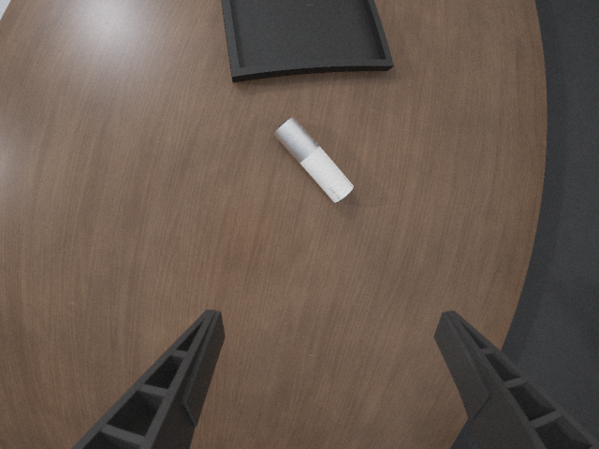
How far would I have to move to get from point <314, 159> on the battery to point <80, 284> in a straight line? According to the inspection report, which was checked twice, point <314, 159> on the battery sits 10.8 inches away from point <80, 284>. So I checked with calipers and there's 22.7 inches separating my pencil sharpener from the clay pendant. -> It's 10.8 inches.
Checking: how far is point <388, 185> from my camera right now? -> That's 11.8 inches.
